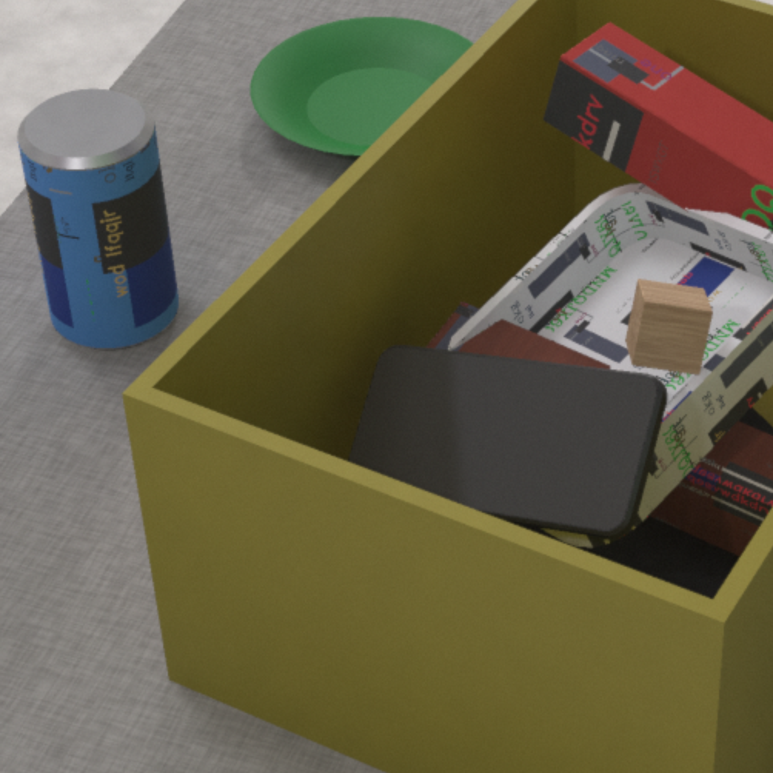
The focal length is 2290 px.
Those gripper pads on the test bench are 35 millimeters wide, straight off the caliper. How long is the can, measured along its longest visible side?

133 millimeters

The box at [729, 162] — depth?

1032 millimeters

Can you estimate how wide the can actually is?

65 millimeters

